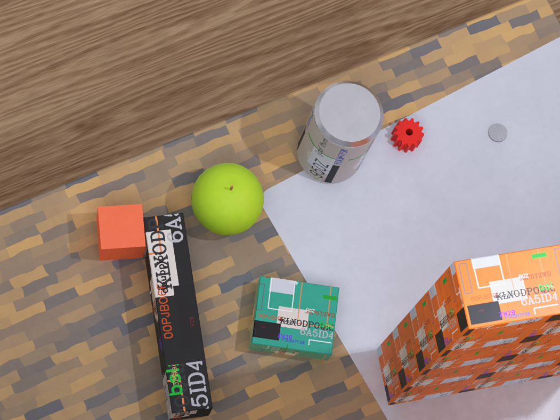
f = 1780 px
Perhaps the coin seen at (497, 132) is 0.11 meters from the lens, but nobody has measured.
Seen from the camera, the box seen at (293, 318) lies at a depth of 1.7 meters.
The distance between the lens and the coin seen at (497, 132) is 1.81 meters.
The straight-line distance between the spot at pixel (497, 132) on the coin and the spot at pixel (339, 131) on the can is 0.22 meters.
